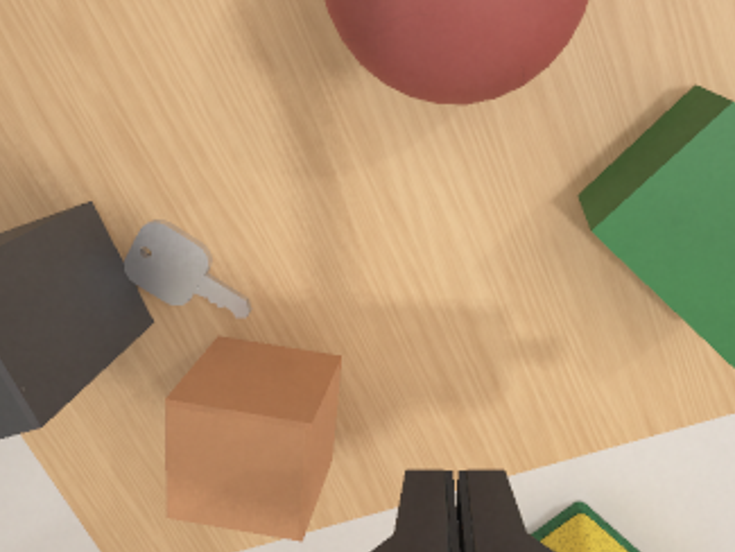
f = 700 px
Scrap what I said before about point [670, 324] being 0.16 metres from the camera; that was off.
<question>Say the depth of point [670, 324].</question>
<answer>about 0.226 metres</answer>
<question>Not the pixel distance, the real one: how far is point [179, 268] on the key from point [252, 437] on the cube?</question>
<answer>about 0.067 metres</answer>
